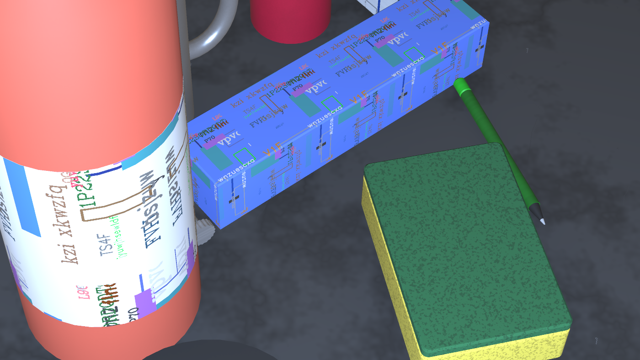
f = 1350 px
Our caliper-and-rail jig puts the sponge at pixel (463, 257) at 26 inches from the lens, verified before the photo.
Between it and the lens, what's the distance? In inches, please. 26 inches
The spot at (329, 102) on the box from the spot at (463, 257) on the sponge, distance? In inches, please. 4.5 inches
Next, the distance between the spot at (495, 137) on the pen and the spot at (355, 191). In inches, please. 3.3 inches
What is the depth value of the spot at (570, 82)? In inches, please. 30.6 inches
